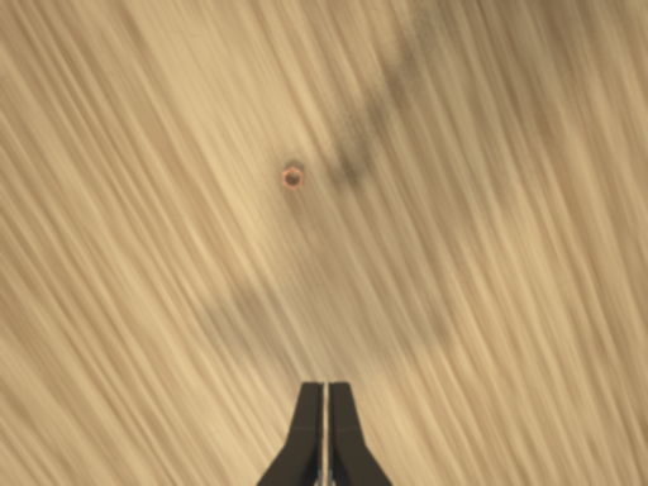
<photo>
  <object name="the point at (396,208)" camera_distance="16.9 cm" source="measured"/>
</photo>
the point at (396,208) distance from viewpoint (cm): 16.9
